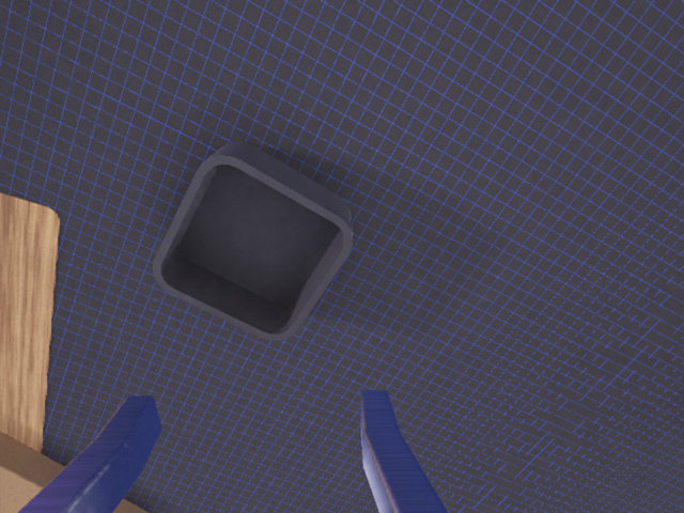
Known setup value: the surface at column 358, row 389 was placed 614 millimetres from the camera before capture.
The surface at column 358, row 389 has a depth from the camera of 614 millimetres.
